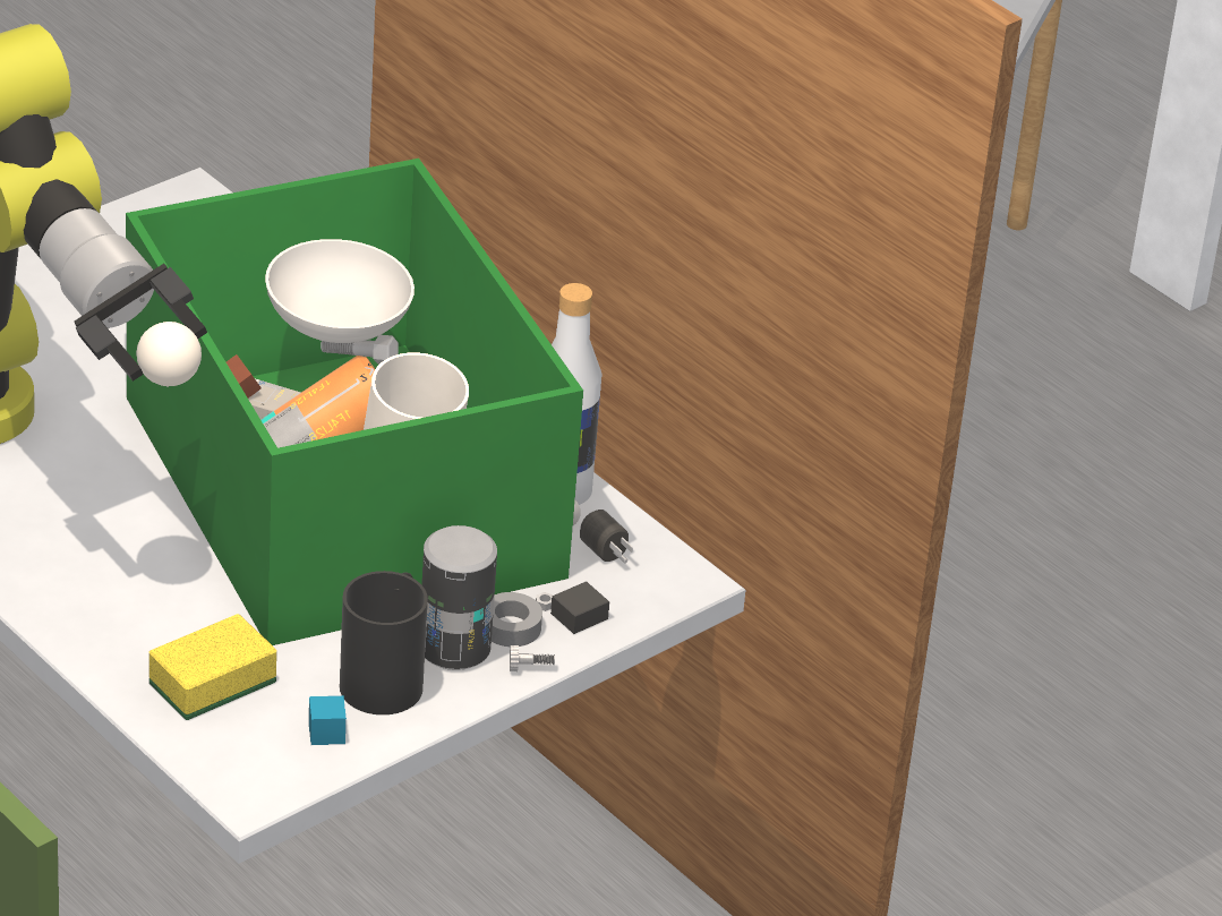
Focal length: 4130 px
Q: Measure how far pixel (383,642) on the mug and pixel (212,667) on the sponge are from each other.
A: 0.16 m
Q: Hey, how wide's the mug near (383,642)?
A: 0.07 m
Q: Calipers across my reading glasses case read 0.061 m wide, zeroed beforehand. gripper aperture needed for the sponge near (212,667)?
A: 0.07 m
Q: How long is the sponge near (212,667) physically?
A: 0.11 m
